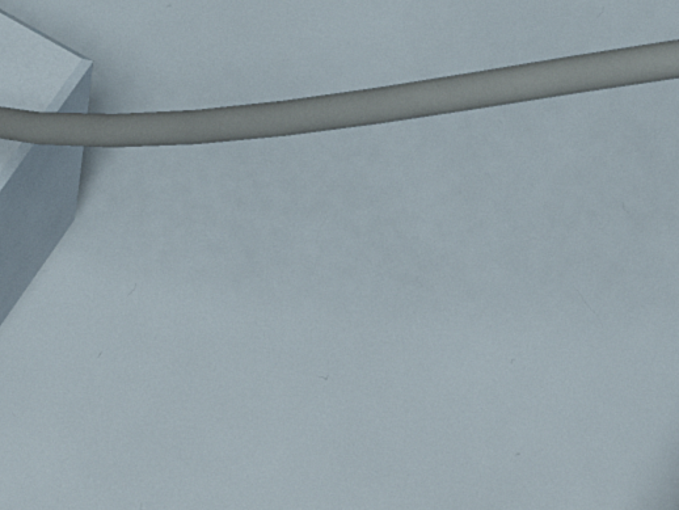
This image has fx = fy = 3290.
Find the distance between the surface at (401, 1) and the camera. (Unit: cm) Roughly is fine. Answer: 87
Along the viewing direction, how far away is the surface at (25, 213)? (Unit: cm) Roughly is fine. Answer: 77
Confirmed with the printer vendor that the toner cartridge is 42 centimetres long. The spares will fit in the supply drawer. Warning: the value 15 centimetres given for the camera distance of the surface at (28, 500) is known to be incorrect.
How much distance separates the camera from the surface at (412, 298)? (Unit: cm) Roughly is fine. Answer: 83
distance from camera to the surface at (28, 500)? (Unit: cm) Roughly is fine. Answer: 80
